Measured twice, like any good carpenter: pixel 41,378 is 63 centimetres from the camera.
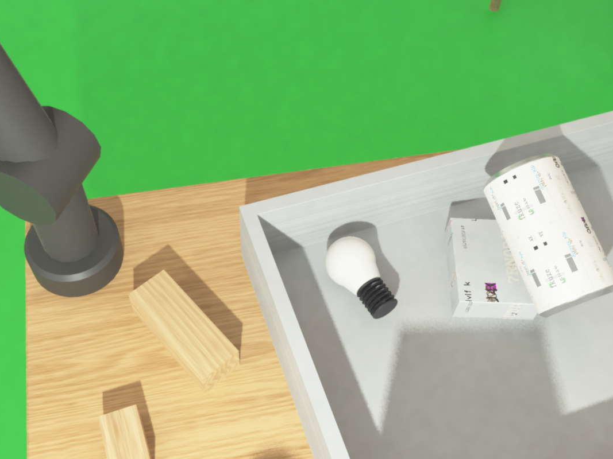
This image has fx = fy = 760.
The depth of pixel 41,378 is 63 centimetres.
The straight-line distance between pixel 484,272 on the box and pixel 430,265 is 6 centimetres.
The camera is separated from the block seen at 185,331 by 63 centimetres.
